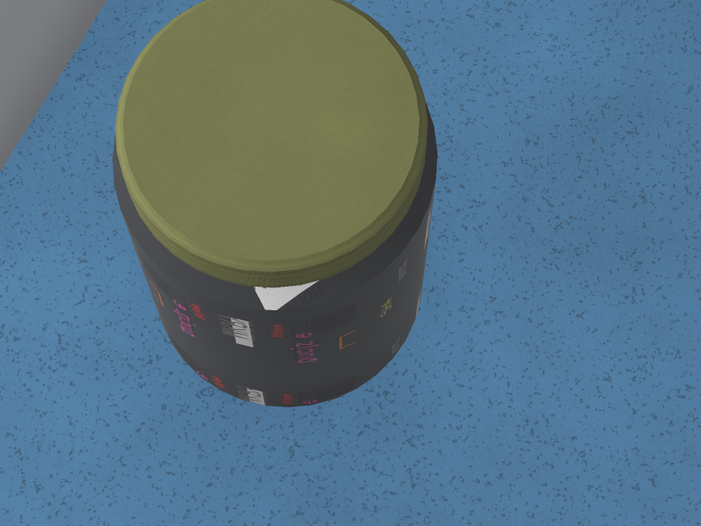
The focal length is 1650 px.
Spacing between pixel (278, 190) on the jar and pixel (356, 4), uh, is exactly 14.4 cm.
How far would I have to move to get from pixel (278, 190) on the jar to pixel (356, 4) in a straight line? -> 14.4 cm
